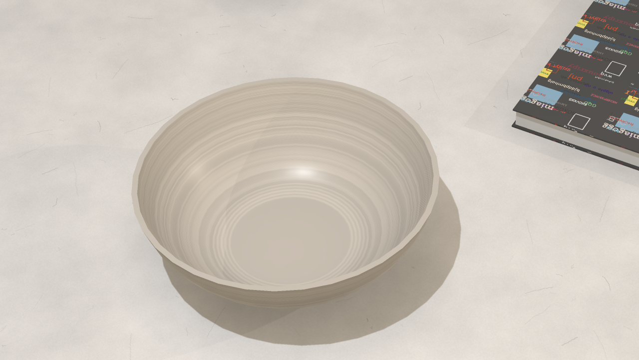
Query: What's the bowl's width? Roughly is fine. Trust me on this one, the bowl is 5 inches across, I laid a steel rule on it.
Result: 5 inches
